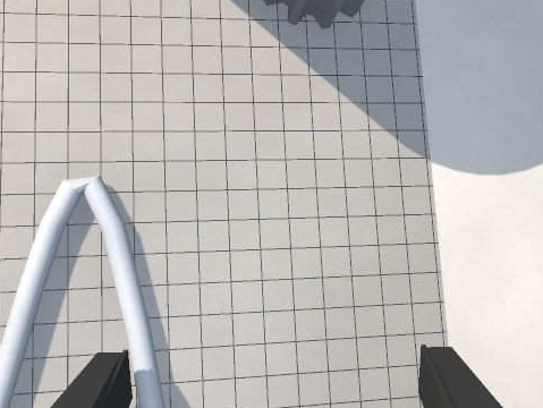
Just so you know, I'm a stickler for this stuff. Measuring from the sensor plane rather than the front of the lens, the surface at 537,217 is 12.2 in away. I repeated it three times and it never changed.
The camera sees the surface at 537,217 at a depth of 12.2 in.
